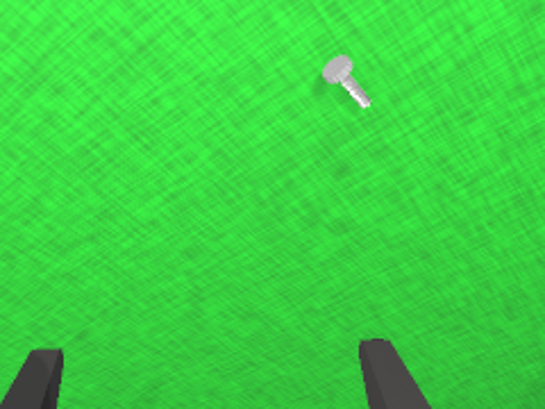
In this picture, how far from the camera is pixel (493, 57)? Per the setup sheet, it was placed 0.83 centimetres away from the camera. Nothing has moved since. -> That 0.83 centimetres doesn't fit this picture. I'd estimate 28.1 centimetres.
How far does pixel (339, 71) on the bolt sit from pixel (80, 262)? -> 19.8 centimetres
